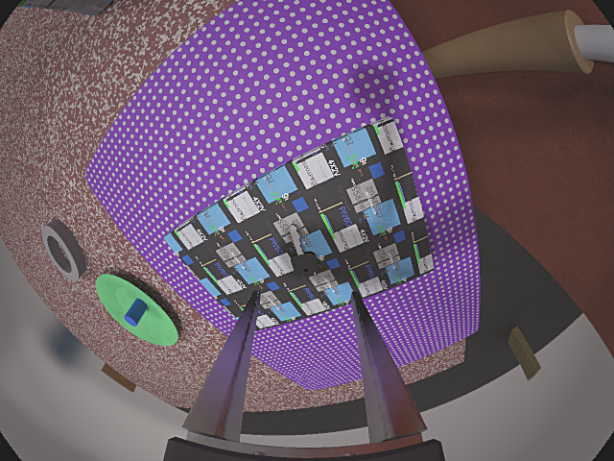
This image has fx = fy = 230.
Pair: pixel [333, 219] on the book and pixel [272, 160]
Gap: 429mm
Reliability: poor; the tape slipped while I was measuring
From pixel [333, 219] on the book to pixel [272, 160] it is 70mm.
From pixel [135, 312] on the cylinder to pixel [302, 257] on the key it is 270mm.
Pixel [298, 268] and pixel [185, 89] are 192mm apart.
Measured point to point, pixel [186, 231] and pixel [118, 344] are 503mm apart.
